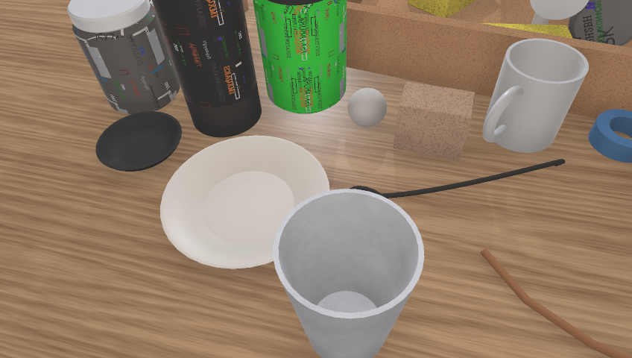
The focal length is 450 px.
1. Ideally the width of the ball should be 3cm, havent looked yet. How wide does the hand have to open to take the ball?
4cm.
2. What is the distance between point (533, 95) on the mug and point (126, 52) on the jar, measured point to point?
38cm.
